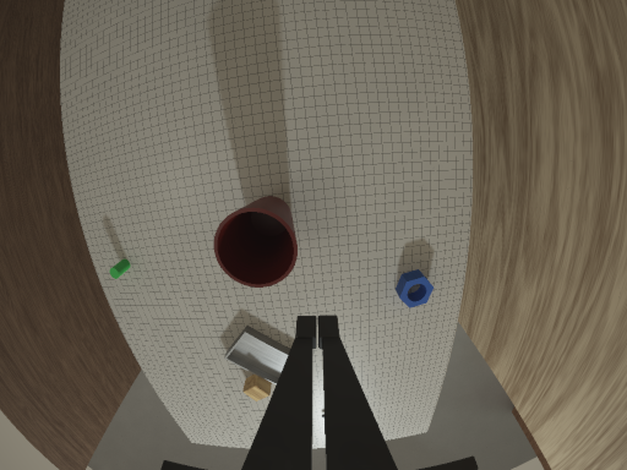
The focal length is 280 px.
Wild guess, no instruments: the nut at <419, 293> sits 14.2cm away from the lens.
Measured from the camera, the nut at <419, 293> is 32.9cm away.
